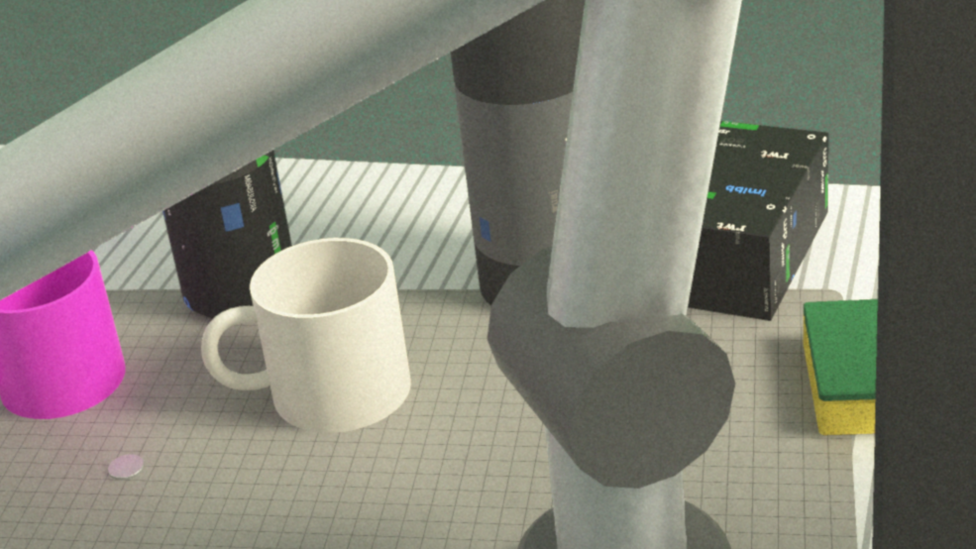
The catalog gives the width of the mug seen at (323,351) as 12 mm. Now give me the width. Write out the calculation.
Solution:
12 mm can't be right, so I'll go by the picture.
Distance from the camera ≈ 99.7 cm
Edge pixels: (202, 355), (401, 324)
Apparent size = √((401 - 202)² + (355 - 324)²) = 201 px
Focal length ≈ 1660 px
Physical size = distance from the camera × apparent size / focal length = 99.7 × 201 / 1660 = 12.1 cm
